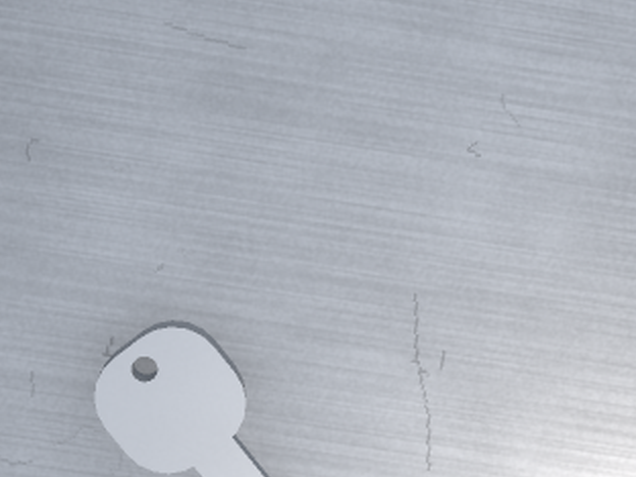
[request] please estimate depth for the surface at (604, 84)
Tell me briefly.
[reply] It's 7.3 in away.
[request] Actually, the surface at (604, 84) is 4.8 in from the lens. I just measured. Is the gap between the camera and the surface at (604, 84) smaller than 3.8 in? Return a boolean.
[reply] false
